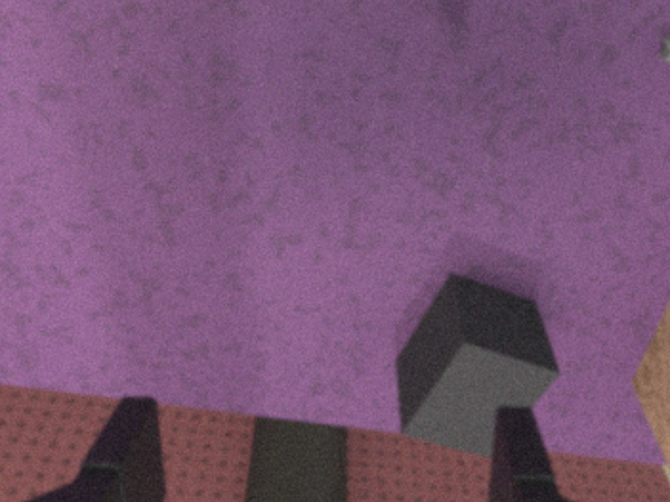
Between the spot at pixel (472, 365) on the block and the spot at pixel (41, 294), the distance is 169 millimetres.
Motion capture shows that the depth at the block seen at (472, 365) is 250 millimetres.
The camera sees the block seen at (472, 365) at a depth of 250 millimetres.
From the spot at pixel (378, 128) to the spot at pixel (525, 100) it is 50 millimetres.
